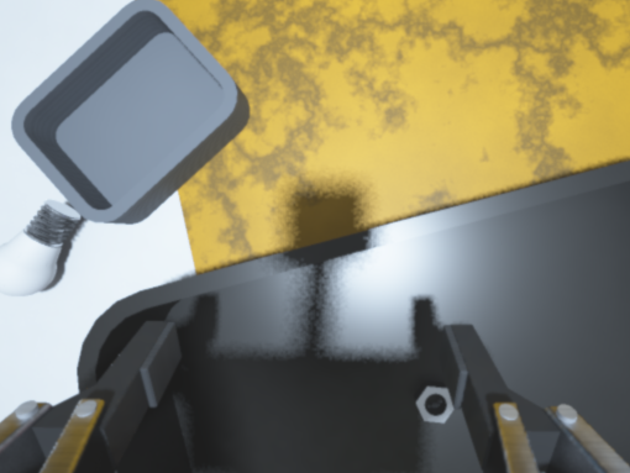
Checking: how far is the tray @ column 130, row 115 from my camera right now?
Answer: Approx. 0.212 m.
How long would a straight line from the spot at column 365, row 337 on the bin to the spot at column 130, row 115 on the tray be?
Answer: Approx. 0.162 m.
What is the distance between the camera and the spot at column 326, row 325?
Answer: Approx. 0.202 m.
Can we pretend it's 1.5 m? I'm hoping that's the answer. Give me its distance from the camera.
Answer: Approx. 0.202 m.
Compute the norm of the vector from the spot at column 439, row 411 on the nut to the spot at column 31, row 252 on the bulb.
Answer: Approx. 0.203 m.
